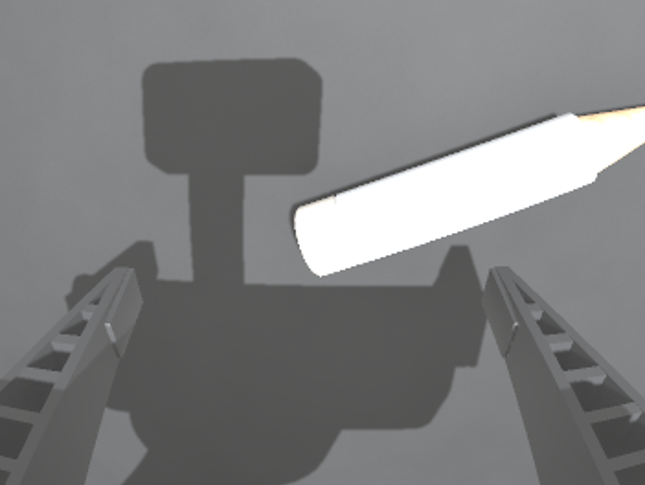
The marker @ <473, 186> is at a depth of 10.7 centimetres.
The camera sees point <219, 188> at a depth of 12.9 centimetres.
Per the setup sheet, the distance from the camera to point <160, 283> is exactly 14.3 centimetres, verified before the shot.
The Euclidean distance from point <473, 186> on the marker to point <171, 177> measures 7.7 centimetres.
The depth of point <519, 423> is 16.9 centimetres.
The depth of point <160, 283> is 14.3 centimetres.
